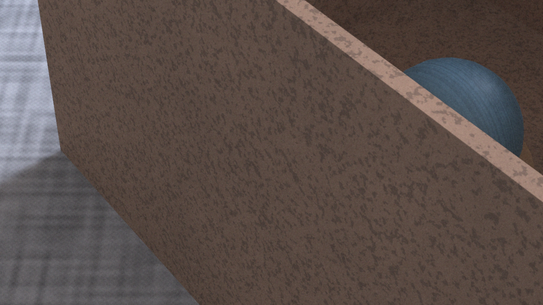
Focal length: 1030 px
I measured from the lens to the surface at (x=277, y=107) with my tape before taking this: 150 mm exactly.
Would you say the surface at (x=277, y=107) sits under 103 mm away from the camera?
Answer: No
